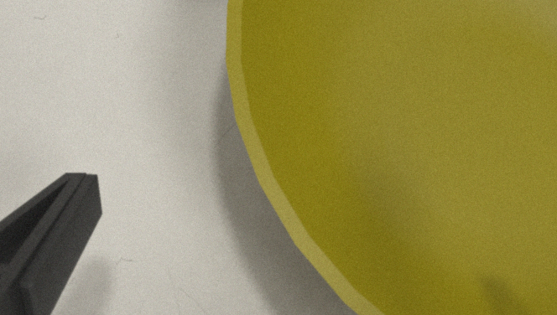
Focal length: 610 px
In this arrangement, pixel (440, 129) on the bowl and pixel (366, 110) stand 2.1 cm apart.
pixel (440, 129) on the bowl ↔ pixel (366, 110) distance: 2.1 cm.
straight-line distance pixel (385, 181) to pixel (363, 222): 1.7 cm.
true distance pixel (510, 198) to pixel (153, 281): 9.4 cm.
